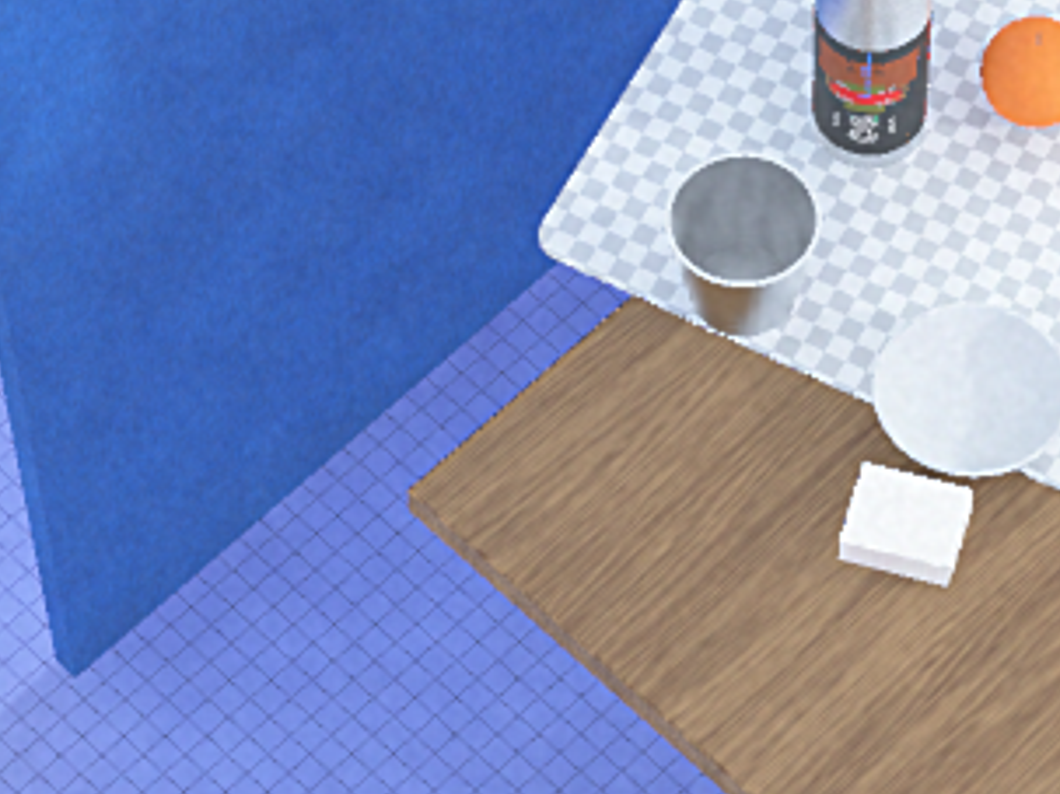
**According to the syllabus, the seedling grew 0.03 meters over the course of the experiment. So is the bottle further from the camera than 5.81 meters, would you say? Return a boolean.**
false

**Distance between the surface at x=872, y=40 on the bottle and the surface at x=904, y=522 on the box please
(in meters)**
about 0.27 meters

